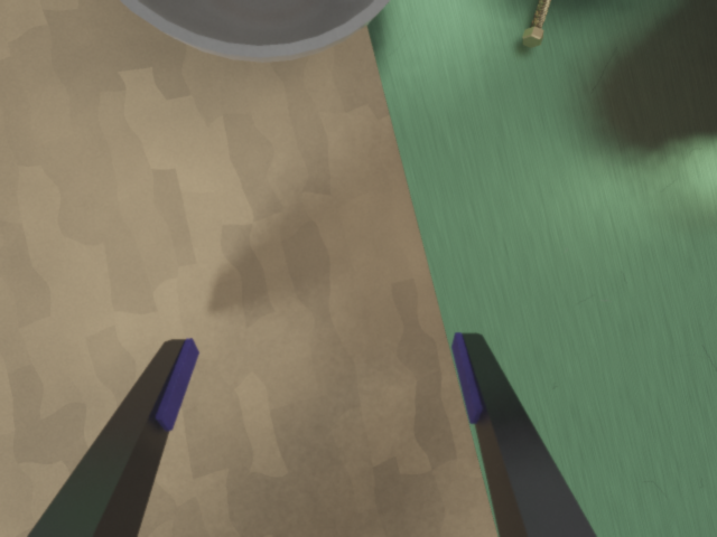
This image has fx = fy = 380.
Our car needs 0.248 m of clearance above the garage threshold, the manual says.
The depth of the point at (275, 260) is 0.131 m.
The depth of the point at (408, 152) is 0.135 m.
